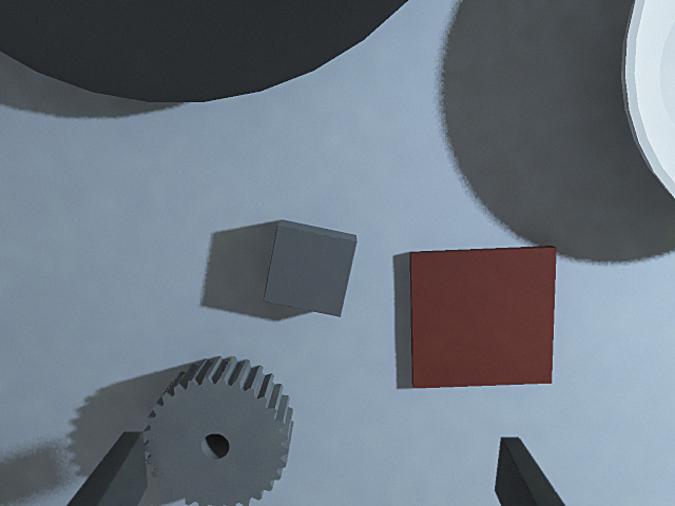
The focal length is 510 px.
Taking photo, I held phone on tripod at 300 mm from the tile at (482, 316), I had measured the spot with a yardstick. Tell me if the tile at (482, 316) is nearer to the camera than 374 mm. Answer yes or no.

yes

